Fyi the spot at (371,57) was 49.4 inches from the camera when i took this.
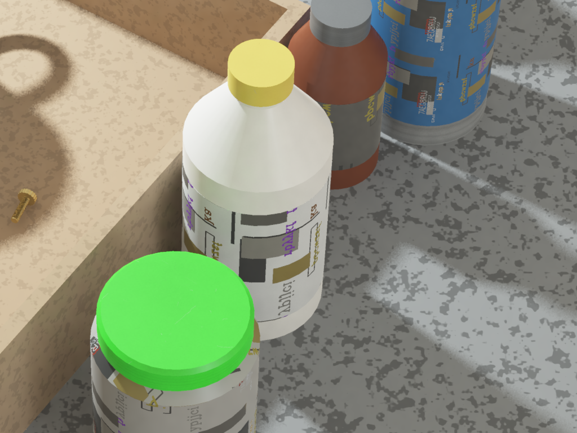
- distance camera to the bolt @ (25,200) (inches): 50.6
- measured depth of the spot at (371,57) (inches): 49.4
